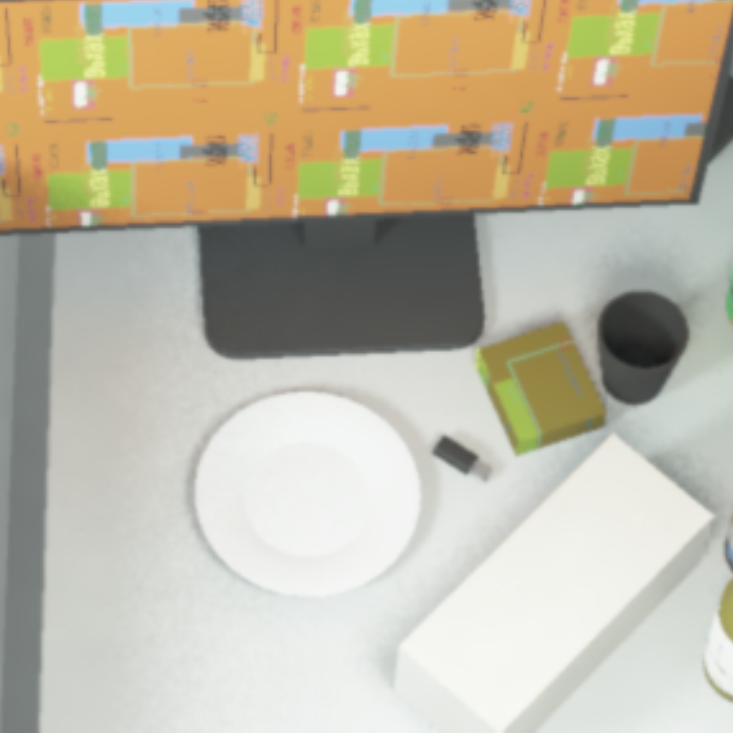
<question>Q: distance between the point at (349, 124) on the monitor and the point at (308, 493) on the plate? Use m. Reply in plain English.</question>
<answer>Just about 0.29 m.</answer>
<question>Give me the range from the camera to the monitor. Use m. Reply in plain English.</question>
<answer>Roughly 2.82 m.</answer>
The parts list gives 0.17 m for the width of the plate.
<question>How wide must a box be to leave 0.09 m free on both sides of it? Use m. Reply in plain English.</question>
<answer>It works out to 0.35 m.</answer>
